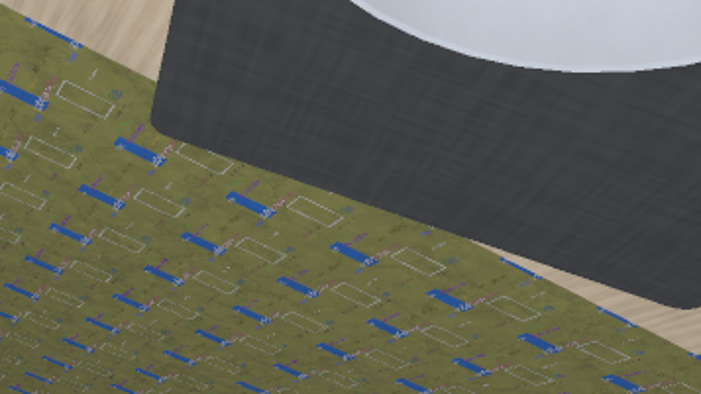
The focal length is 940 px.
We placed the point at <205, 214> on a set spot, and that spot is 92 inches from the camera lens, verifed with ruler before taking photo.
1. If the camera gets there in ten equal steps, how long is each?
9.2 inches
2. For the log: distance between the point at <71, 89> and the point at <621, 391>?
around 67.4 inches
